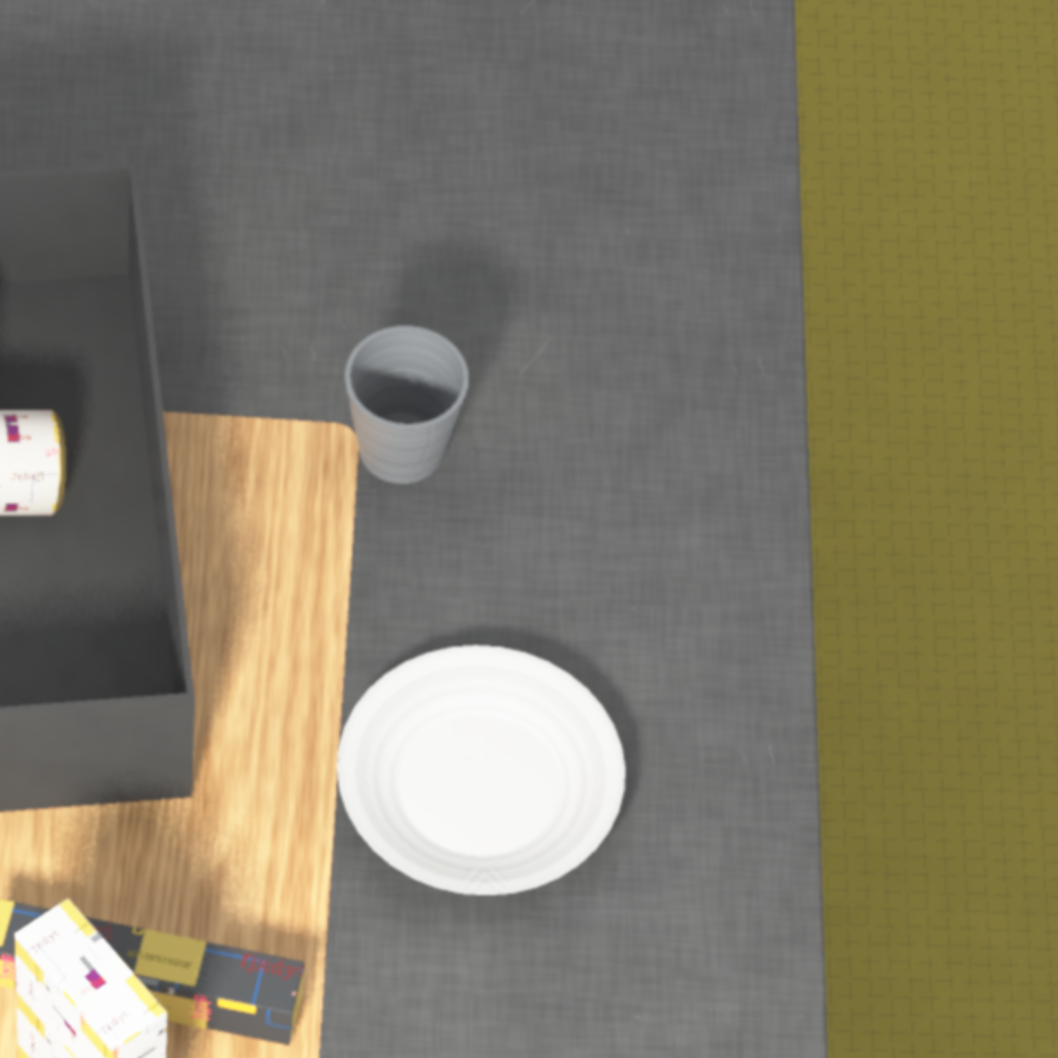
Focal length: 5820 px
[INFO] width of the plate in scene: 0.6 ft
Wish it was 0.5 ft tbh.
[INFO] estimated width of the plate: 0.6 ft
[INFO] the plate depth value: 11.9 ft
